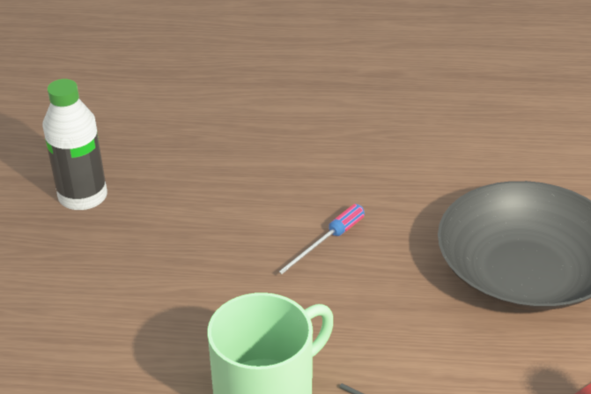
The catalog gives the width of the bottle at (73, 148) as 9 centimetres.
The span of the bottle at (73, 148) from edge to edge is 9 centimetres.
